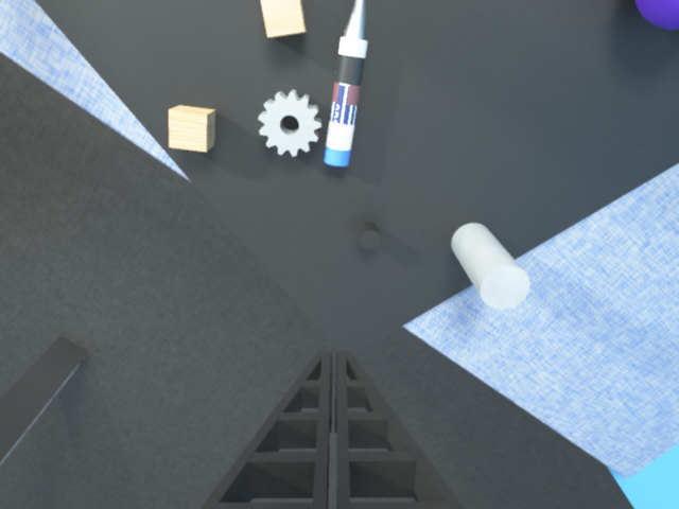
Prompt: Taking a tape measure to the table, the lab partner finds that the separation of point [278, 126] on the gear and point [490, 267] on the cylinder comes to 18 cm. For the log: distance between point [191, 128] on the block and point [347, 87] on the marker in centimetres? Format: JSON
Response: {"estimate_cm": 11.4}

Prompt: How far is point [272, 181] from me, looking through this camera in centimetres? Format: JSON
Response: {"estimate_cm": 37.4}

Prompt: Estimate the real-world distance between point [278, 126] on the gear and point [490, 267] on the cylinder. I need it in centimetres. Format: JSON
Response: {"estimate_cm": 18}

